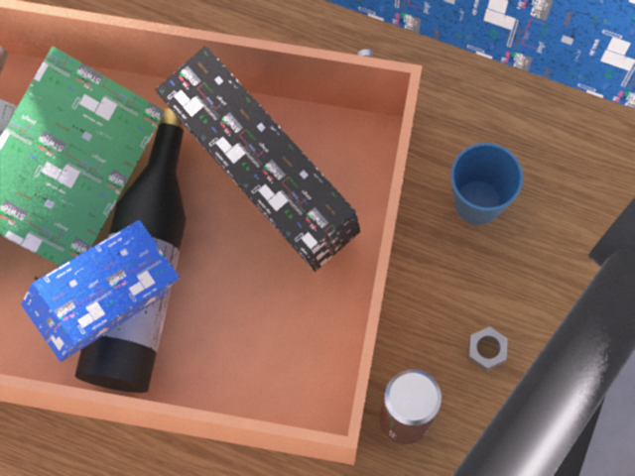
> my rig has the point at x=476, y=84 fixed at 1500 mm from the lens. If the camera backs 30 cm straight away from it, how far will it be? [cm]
That comes to 180 cm.
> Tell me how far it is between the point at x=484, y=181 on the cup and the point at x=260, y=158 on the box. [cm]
I get 32.4 cm.
